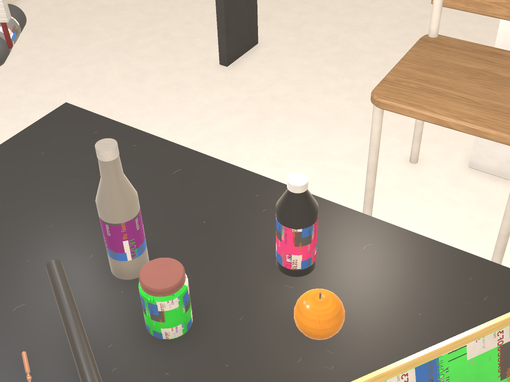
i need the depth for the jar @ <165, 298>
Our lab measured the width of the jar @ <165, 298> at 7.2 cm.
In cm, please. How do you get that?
True size ≈ 7.2 cm (as stated)
Edges: (141, 301), (189, 295)
Size in the image = sqrt((189 - 141)^2 + (301 - 295)^2) = 48 px
Focal length ≈ 680 px
Depth = focal length * true size / size in the image = 680 * 7.2 / 48 = 102.0 cm
